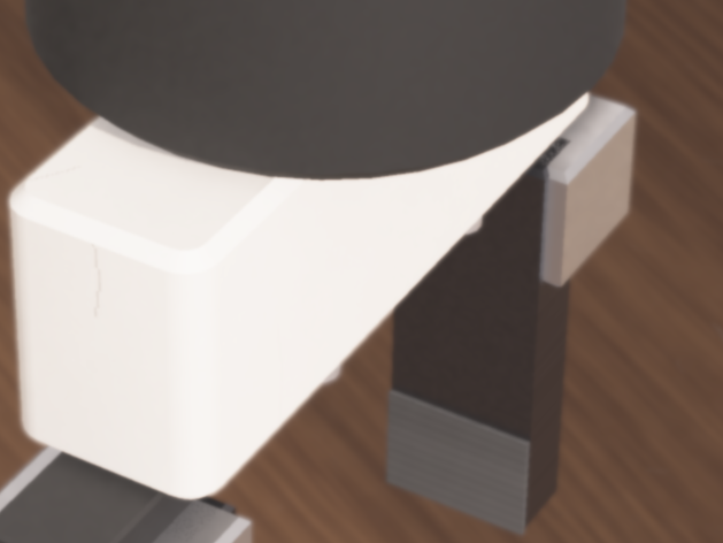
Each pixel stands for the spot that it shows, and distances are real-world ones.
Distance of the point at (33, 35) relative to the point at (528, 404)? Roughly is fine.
11 cm.
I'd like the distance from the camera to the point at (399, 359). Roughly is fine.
47 cm.
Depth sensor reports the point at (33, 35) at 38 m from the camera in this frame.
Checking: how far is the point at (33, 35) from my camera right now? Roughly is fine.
It looks closer to 38 cm, so I'd double-check that 38 m.
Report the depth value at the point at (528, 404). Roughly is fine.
47 cm.
